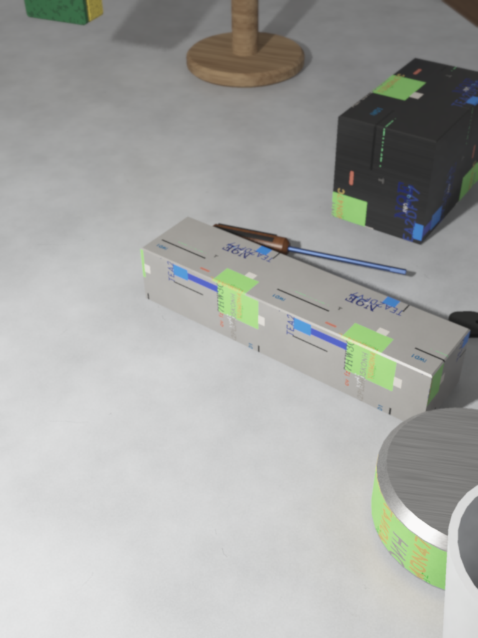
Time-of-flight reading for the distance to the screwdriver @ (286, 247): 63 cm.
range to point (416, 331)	49.7 cm
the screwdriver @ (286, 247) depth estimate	63 cm
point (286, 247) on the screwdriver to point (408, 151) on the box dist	11.8 cm
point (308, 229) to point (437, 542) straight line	34 cm
